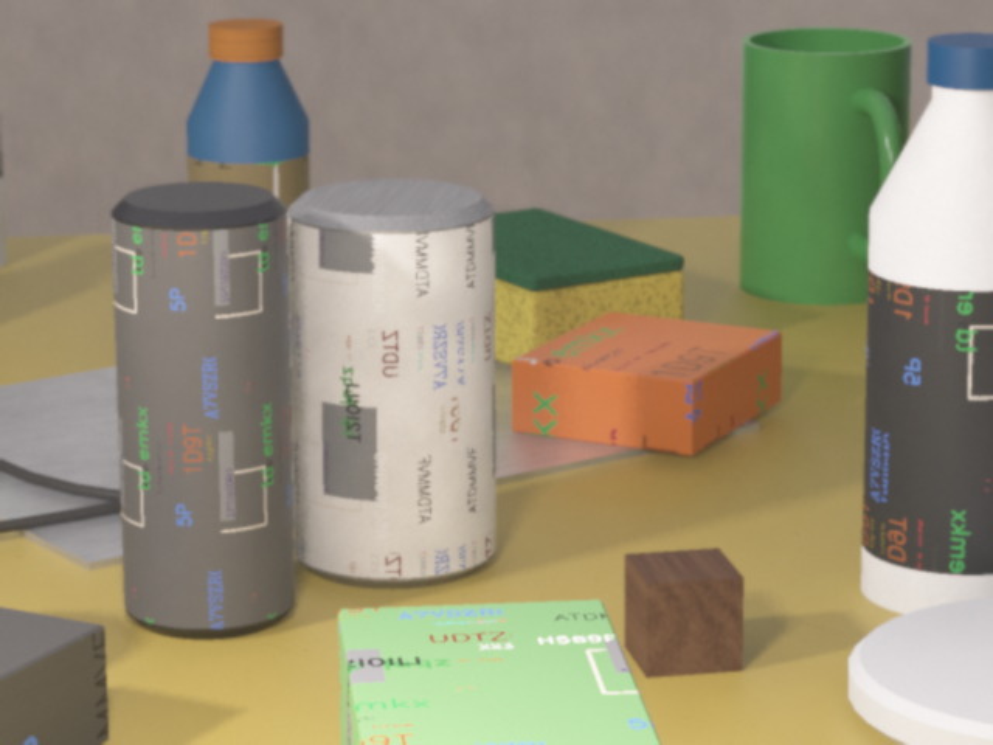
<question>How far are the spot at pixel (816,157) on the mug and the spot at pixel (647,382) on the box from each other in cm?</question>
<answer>25.2 centimeters</answer>
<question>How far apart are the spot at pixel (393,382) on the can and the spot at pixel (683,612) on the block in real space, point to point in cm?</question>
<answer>12.8 centimeters</answer>
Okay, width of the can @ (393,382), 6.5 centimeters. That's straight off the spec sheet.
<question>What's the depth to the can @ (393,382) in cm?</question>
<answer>107 centimeters</answer>
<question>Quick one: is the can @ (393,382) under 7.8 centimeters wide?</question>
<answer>yes</answer>
